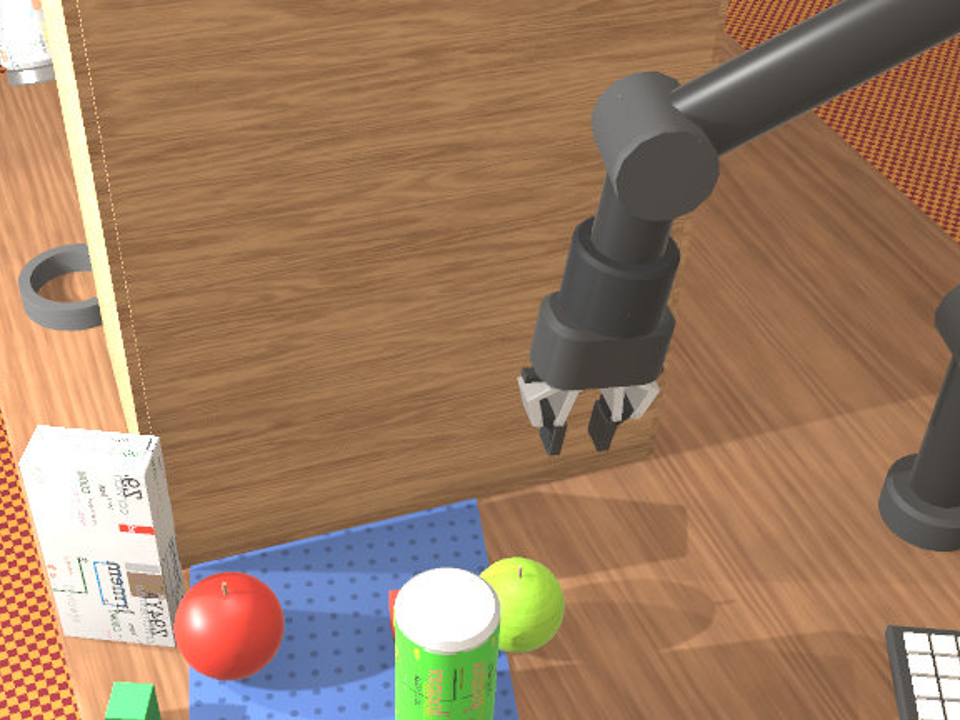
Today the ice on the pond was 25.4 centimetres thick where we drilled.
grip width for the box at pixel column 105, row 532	8.6 centimetres
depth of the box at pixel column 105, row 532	91 centimetres
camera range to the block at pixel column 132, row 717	89.8 centimetres
